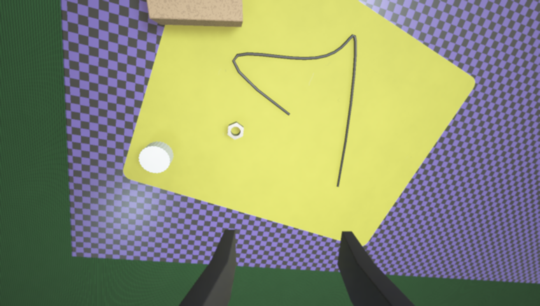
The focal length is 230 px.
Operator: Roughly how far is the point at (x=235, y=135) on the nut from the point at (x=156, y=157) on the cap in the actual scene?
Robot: 10 cm
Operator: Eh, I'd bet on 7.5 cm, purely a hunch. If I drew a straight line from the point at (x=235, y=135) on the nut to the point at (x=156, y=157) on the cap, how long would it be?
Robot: 10 cm
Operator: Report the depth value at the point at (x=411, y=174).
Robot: 37.6 cm
